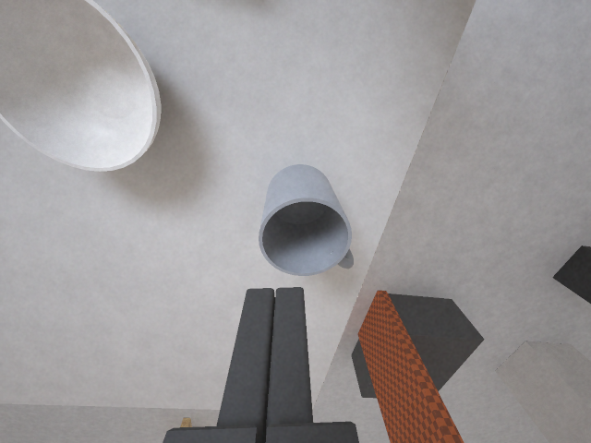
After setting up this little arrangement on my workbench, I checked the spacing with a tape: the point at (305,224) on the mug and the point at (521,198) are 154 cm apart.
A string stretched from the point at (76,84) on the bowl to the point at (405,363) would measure 147 cm.
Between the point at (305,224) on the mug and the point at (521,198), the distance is 154 cm.
